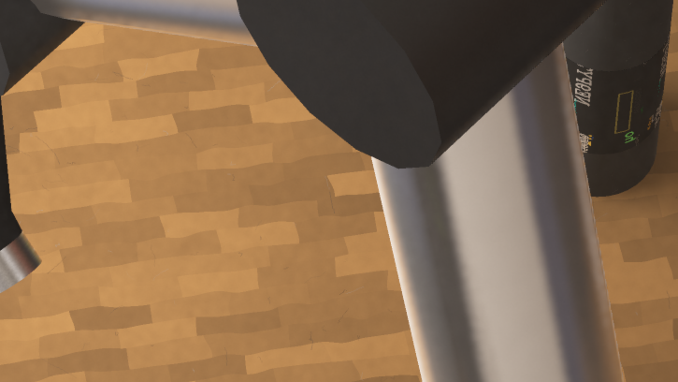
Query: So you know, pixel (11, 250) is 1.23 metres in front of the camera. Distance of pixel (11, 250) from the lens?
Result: 1.23 metres
